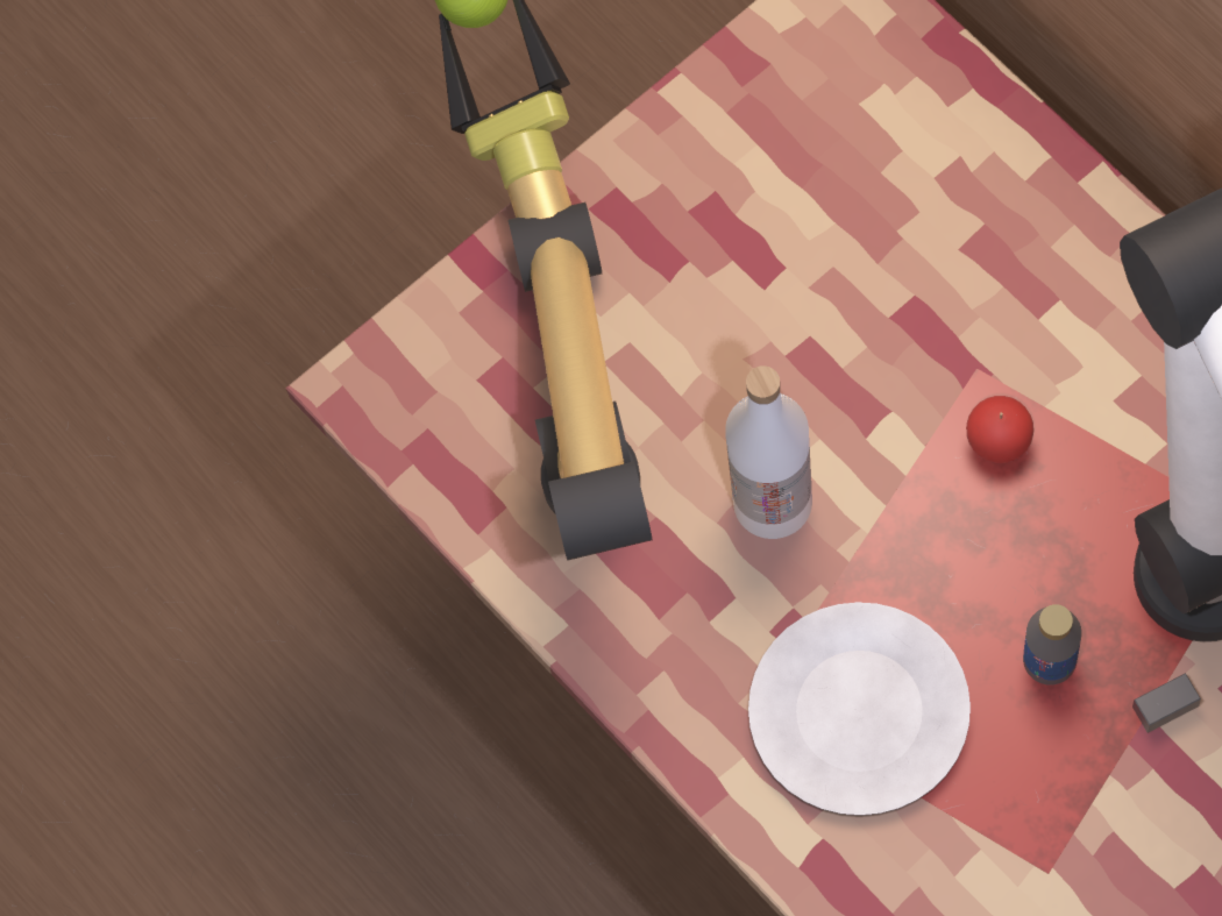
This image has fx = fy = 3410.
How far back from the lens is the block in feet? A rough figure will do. 10
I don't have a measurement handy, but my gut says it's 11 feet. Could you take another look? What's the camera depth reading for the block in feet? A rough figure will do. 10
